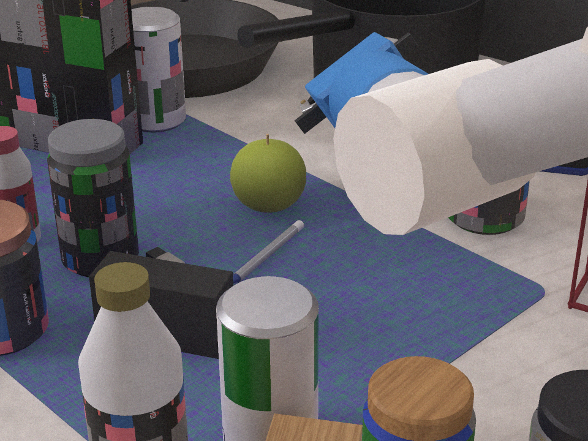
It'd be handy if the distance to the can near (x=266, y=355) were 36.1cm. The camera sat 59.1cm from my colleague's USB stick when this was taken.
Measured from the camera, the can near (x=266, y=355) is 67.5cm away.
